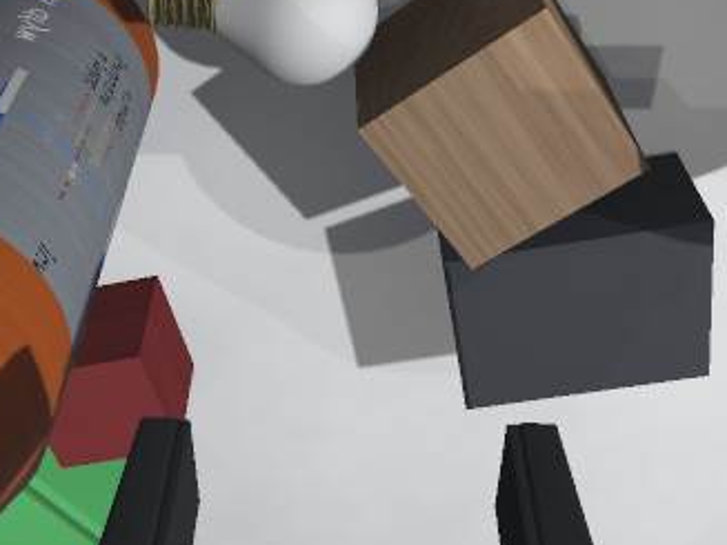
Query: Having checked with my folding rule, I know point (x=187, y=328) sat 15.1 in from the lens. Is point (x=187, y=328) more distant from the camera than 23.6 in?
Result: No
